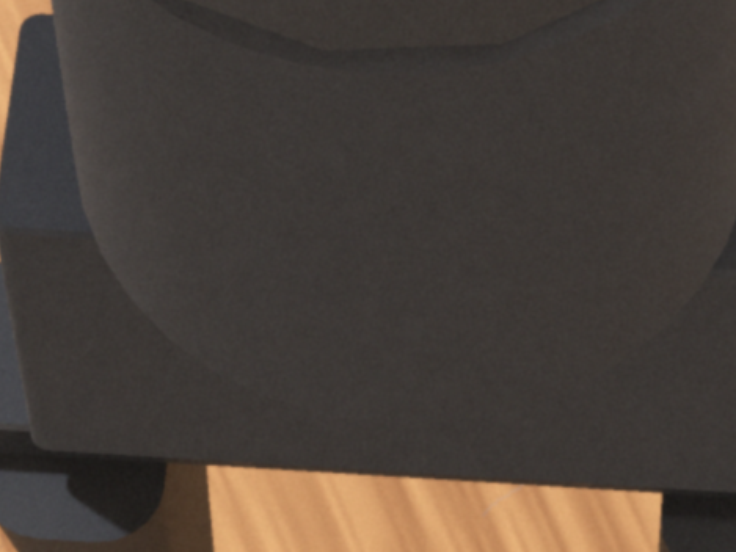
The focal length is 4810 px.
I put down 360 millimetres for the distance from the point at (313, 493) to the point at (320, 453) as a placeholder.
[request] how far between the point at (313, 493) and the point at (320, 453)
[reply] Roughly 285 millimetres.
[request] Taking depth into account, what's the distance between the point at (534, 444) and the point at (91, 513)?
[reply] Roughly 46 millimetres.
